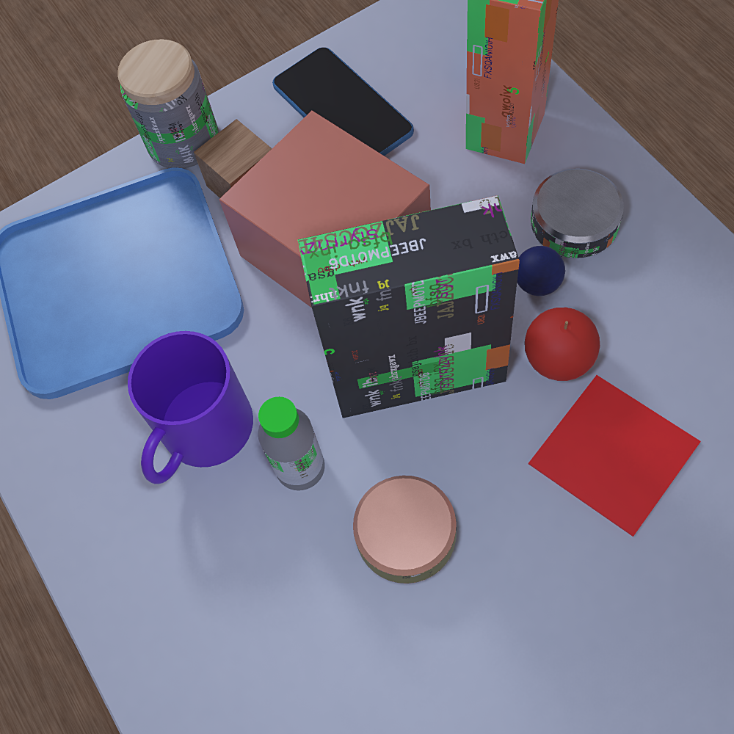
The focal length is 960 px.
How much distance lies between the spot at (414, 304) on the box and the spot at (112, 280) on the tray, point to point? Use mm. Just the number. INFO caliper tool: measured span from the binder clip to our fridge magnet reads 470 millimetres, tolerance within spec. 377
